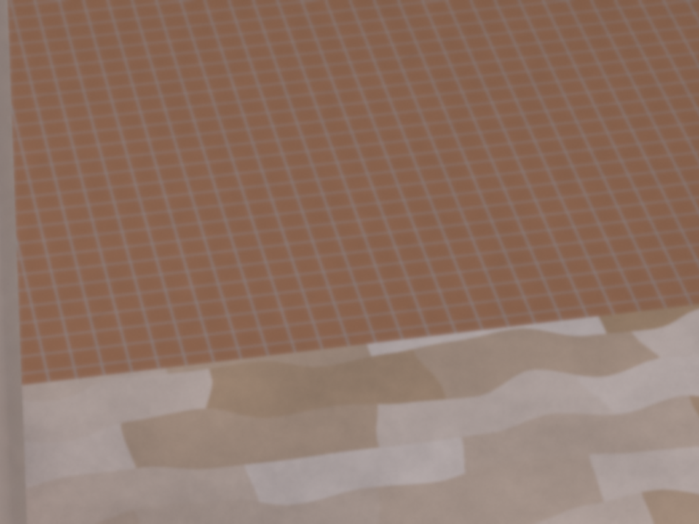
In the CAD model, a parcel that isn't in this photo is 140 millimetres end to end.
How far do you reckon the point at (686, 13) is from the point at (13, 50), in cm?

~55 centimeters

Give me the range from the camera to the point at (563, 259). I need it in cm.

~251.9 centimeters

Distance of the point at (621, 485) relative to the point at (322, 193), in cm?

~146.4 centimeters

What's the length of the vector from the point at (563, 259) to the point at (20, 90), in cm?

~47.2 centimeters

